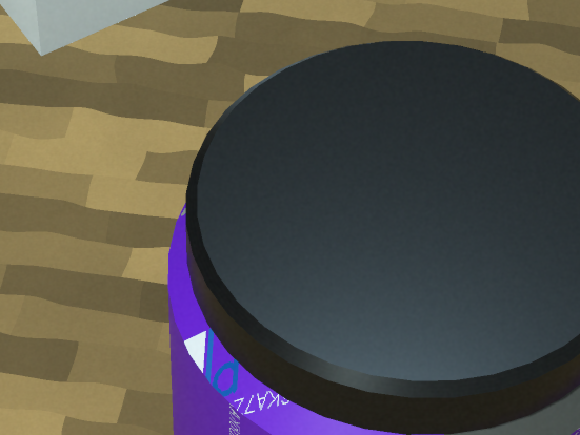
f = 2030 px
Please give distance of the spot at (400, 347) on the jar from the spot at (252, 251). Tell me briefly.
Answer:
~32 millimetres
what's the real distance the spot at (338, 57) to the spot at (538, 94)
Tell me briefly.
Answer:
My estimate is 37 millimetres.
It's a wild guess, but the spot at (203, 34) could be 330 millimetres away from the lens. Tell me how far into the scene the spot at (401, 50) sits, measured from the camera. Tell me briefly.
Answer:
Around 378 millimetres.
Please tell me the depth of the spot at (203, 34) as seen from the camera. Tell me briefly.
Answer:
It's 573 millimetres away.
